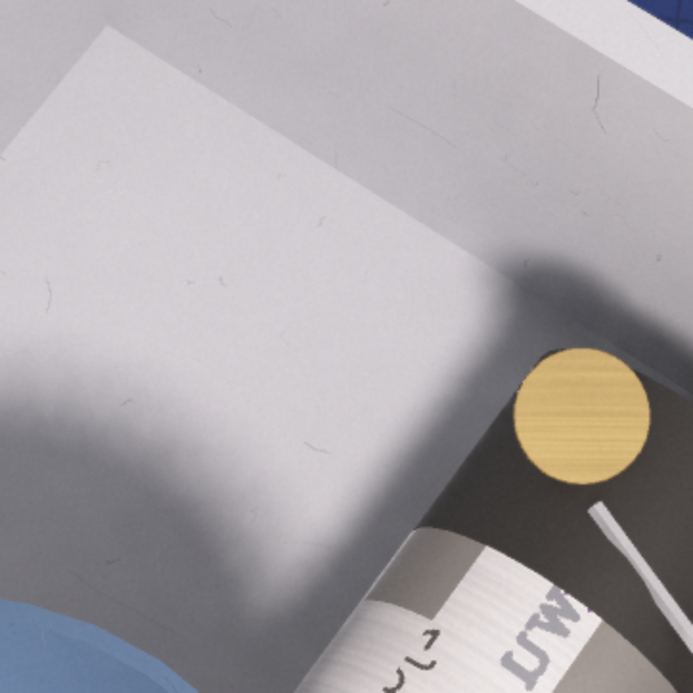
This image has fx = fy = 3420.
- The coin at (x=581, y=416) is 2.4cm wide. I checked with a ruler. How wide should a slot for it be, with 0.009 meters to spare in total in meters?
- 0.033 meters
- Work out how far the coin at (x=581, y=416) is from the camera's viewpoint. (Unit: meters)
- 0.613 meters
